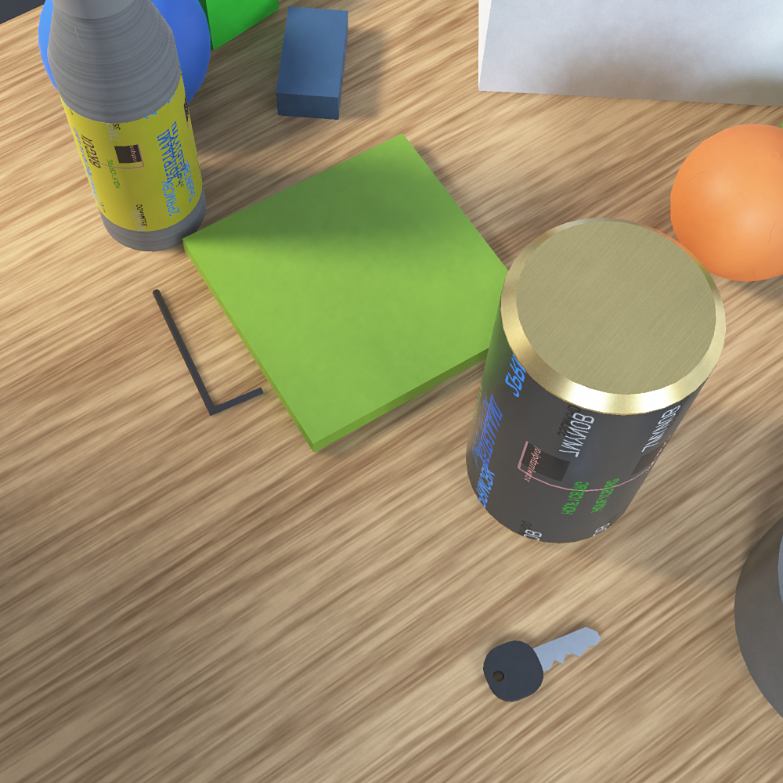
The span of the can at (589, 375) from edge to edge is 6 centimetres.
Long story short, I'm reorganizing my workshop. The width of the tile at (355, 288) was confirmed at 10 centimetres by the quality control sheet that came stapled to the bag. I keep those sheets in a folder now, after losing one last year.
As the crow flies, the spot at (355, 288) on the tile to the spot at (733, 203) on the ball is 14 centimetres.
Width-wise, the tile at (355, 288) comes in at 10 centimetres.
